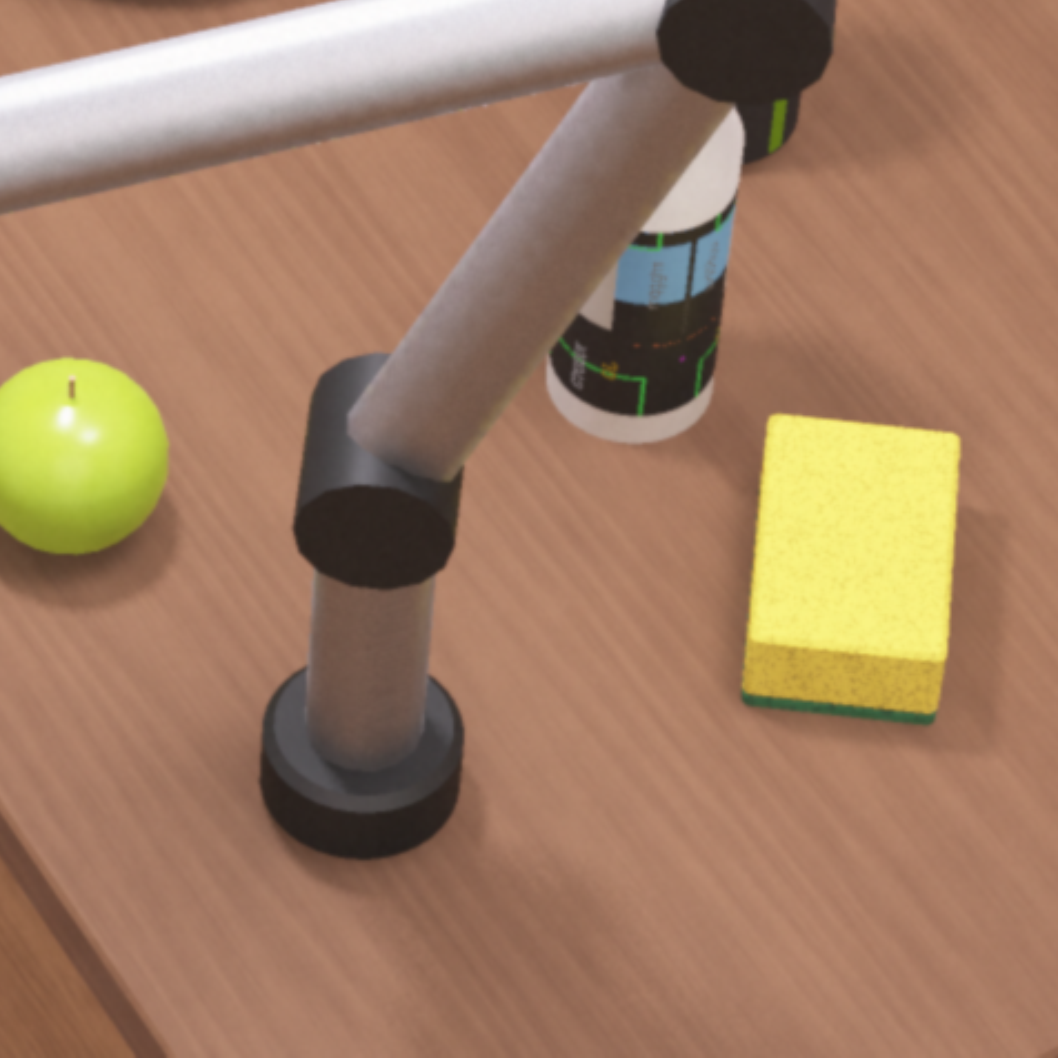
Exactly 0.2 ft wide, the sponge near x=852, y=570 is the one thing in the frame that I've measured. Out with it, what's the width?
0.2 ft

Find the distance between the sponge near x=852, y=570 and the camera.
Roughly 6.8 ft

